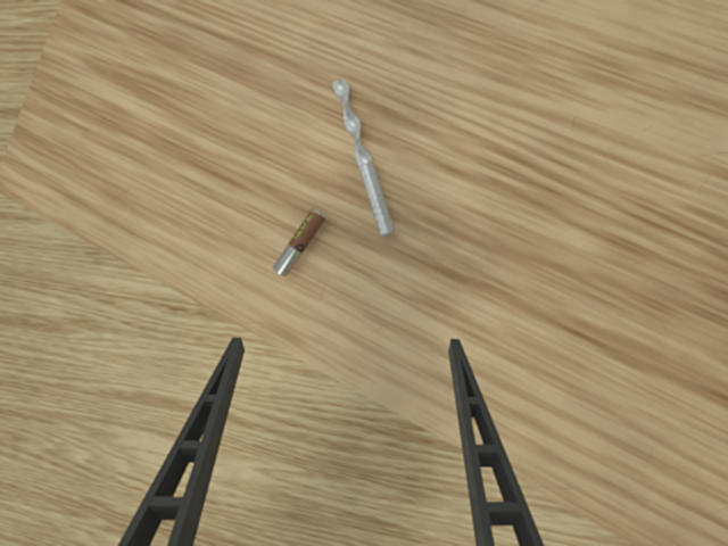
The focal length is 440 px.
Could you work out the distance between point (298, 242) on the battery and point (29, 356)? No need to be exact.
23 cm
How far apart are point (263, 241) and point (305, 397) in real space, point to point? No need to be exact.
10 cm
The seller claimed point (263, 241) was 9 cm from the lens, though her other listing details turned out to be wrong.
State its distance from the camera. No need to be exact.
28 cm
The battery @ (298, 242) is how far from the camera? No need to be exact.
26 cm
